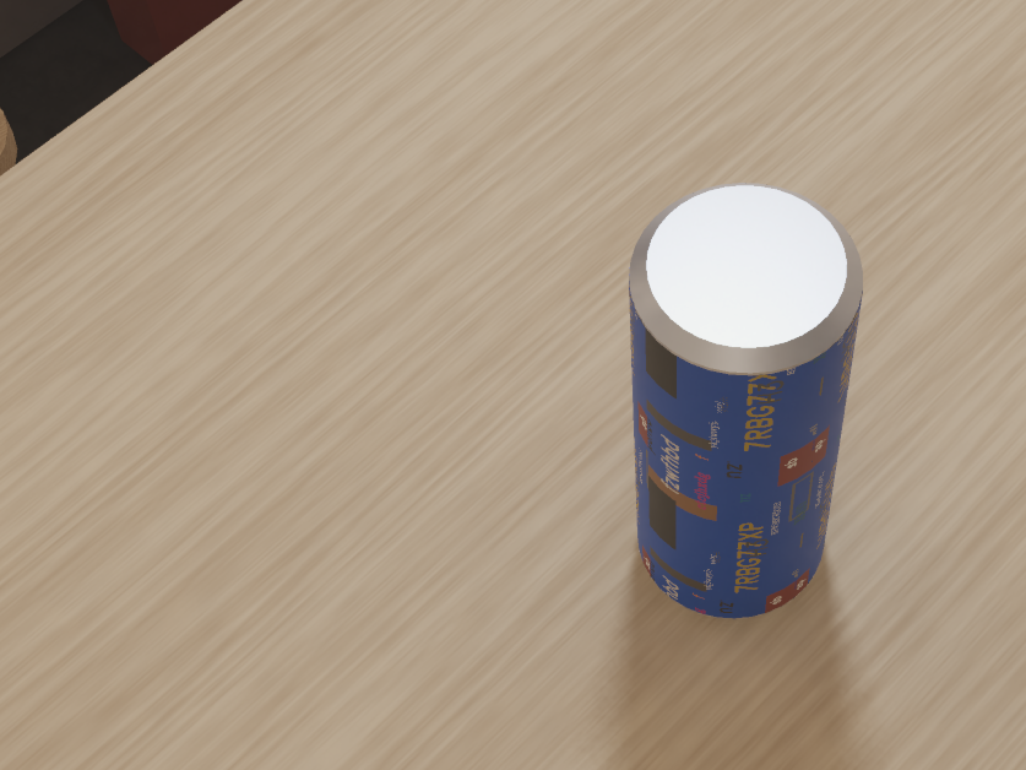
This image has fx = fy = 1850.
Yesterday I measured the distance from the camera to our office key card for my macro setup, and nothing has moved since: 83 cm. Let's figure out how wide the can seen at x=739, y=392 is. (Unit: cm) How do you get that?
Depth: about 44.1 cm
Edge pixels: (633, 400), (845, 400)
Apparent size = 845 - 633 = 212 px
True size = depth * apparent size / focal length = 44.1 * 212 / 1850 = 5.1 cm
